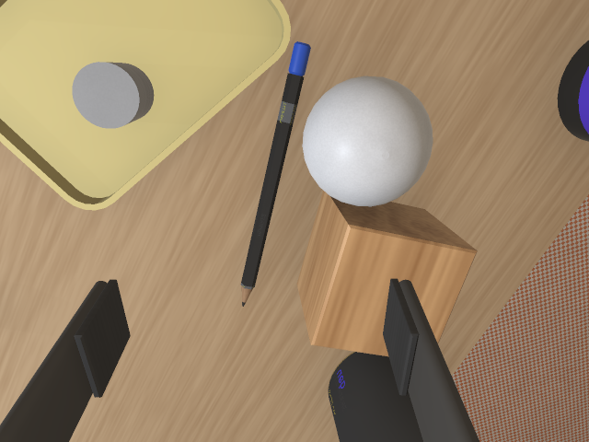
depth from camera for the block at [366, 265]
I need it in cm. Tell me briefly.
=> Around 17.3 centimeters.
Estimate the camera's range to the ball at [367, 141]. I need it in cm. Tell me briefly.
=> Close to 15.8 centimeters.
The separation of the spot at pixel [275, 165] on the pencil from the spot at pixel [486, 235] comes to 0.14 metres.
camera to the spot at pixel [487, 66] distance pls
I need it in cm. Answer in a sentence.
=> It's 22.3 centimeters away.
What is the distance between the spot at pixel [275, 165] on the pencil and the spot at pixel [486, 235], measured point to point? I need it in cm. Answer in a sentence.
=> The answer is 14 centimeters.
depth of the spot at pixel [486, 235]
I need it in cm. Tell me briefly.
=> 25.8 centimeters from the camera.
